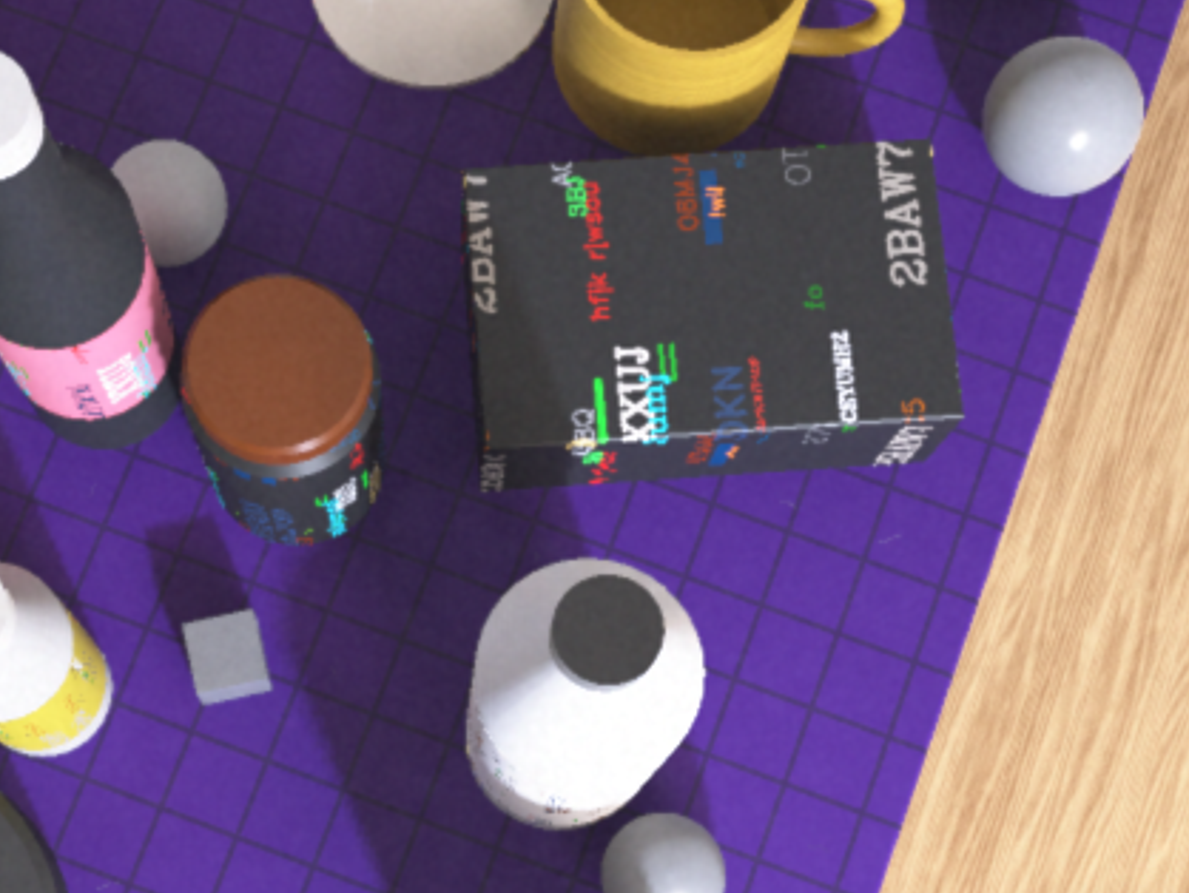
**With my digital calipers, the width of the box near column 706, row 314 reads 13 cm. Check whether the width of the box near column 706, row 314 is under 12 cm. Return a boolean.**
false

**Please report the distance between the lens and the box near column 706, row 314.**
approximately 84 cm

